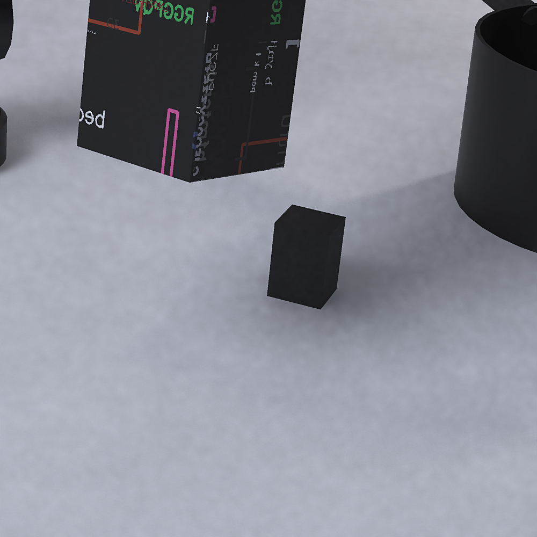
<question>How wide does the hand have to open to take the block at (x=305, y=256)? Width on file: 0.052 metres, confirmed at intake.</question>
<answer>0.052 metres</answer>
